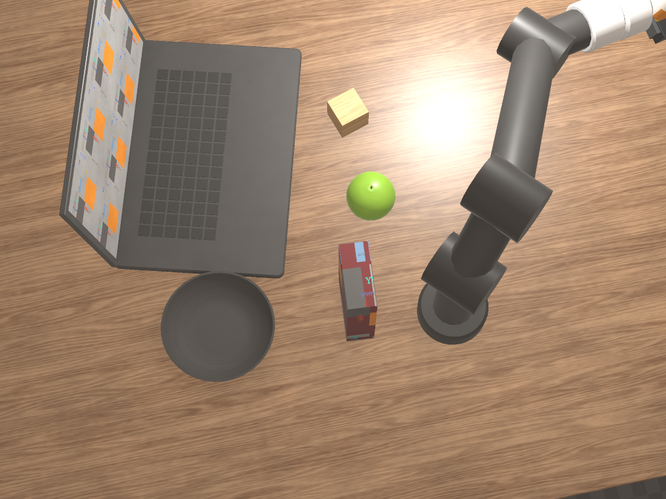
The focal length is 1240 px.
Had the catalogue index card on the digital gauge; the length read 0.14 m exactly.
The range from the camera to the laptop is 1.82 m.
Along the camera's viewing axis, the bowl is 1.75 m out.
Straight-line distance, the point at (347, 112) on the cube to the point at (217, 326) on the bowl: 0.36 m.
